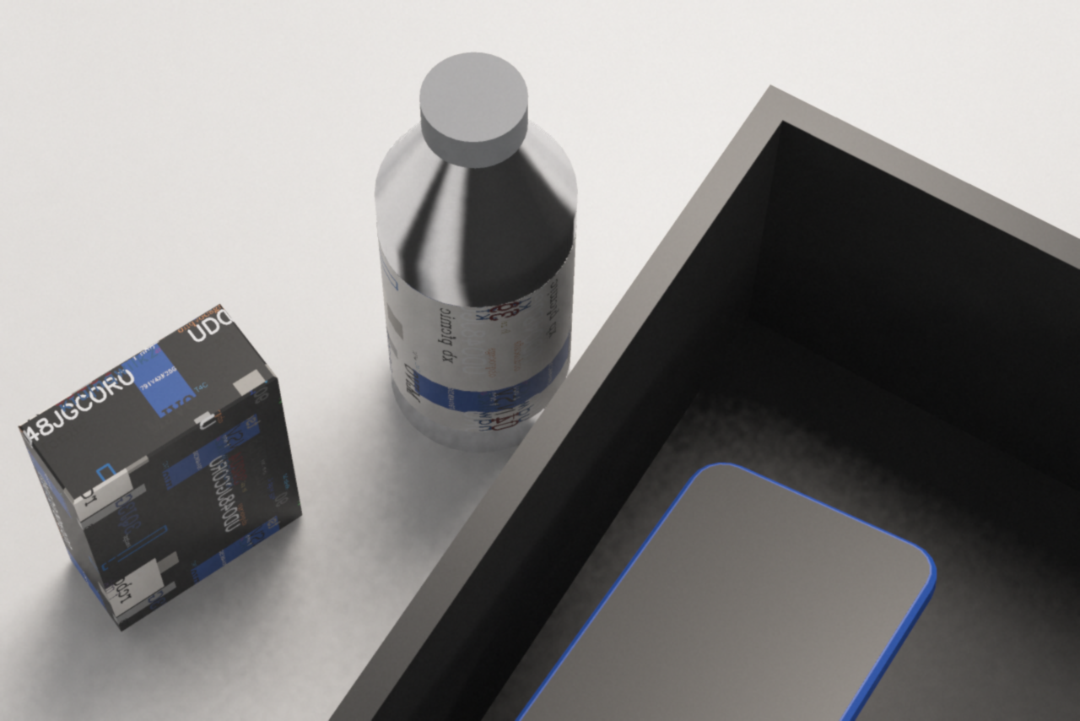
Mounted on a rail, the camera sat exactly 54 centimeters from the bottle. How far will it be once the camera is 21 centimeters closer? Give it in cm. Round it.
33

